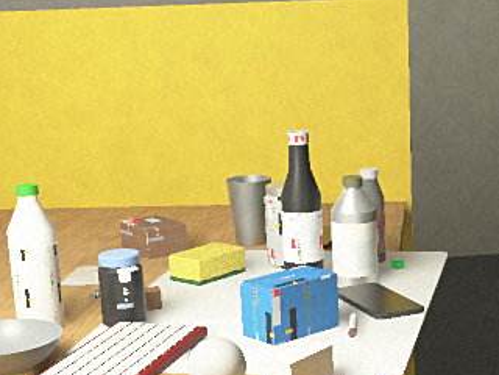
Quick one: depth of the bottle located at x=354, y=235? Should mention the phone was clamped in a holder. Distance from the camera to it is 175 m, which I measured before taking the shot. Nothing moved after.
That 175 m doesn't fit this picture. I'd estimate 175 cm.
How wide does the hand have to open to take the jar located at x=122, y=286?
6 cm
